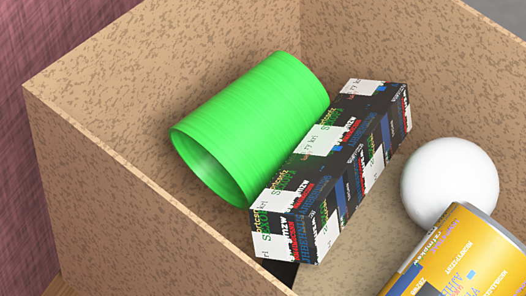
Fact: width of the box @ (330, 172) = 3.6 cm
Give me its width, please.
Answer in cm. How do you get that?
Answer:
True span ≈ 3.6 cm, as given
No estimate is needed, so the answer is 3.6 cm.
